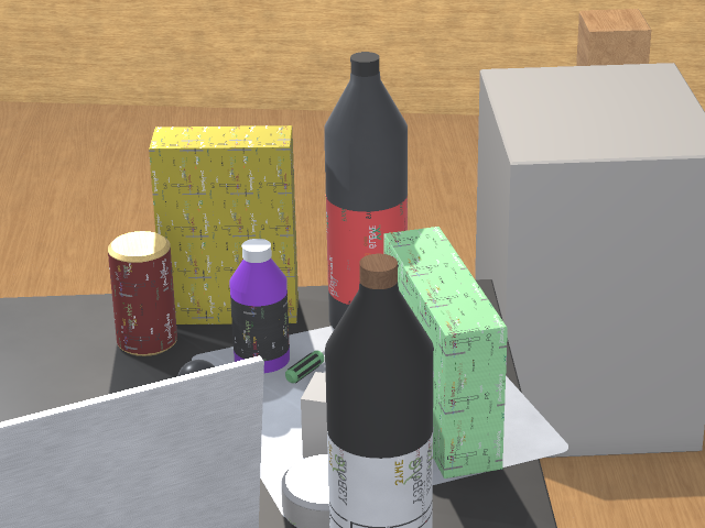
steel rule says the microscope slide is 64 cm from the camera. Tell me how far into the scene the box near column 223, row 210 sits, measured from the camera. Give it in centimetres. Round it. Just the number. 174
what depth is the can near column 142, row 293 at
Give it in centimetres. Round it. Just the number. 171
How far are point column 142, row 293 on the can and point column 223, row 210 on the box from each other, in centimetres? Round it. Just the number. 12
